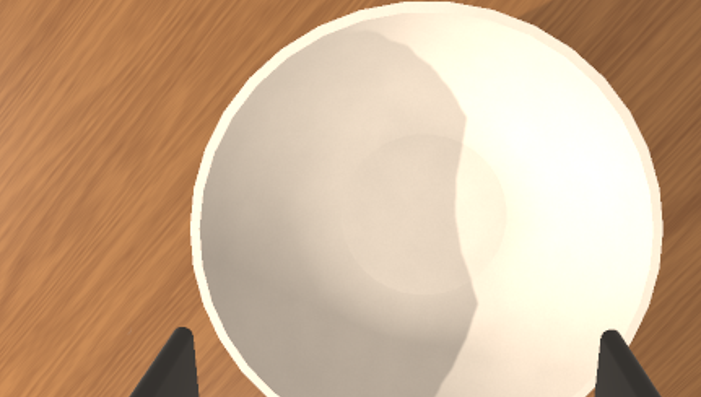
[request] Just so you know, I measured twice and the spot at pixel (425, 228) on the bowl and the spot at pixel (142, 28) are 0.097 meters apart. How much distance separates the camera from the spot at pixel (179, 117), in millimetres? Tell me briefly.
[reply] That's 203 mm.
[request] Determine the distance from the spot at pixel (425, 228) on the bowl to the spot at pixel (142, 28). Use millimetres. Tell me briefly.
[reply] 97 mm
